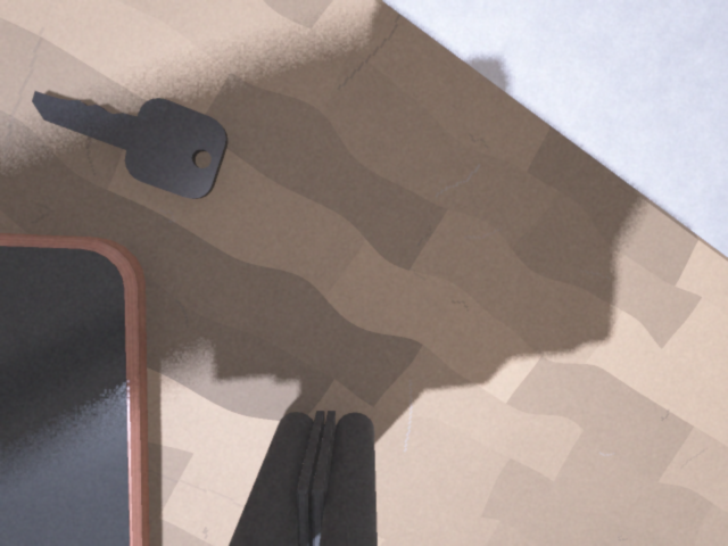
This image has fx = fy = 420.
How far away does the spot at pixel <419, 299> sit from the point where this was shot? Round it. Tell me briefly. Approximately 11 centimetres.
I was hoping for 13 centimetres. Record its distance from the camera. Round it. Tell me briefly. 11 centimetres.
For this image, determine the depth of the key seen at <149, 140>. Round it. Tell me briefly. Close to 9 centimetres.
